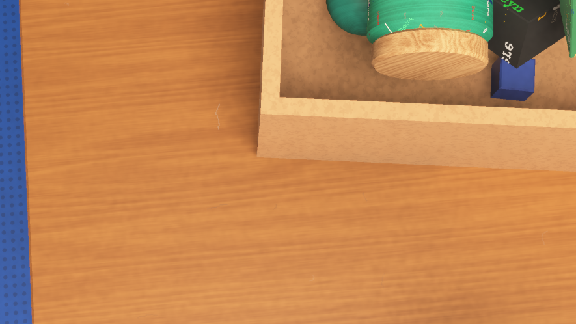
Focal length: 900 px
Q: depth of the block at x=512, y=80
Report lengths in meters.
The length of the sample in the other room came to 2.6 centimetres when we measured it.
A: It's 0.666 m away.
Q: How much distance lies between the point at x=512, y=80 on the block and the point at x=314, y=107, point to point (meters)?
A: It comes to 0.185 m.
